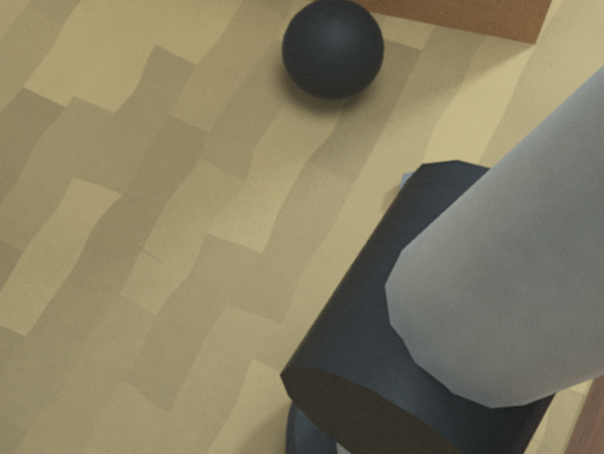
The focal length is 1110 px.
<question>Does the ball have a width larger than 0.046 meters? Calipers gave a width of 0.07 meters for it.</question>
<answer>yes</answer>
